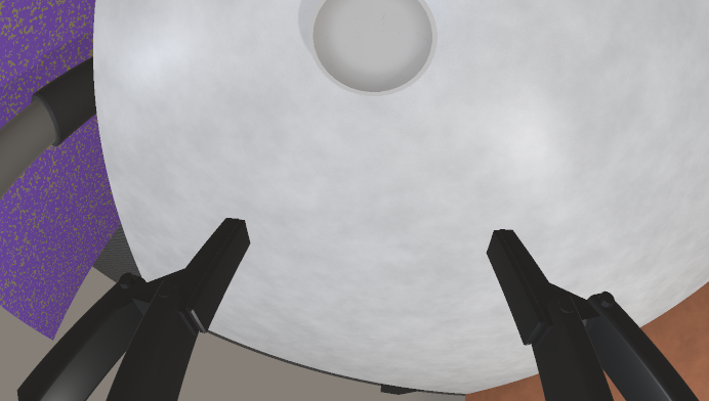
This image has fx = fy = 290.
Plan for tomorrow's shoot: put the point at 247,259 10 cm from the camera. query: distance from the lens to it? 36.8 cm
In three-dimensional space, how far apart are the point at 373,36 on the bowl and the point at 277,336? 61.7 cm
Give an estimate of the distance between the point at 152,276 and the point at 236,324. 22.1 cm
